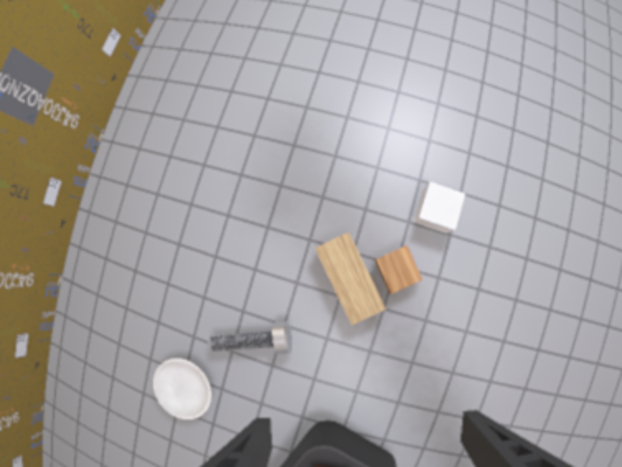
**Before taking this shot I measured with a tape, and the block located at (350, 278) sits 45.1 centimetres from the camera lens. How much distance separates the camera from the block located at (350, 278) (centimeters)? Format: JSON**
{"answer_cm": 45.1}

